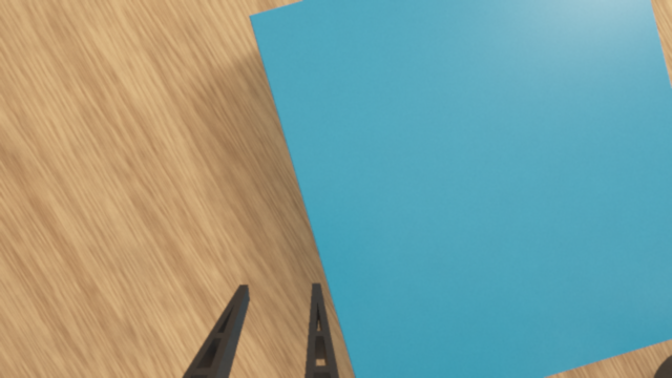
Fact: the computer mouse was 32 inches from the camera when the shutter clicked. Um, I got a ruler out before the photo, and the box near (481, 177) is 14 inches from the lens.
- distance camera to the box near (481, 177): 14 inches
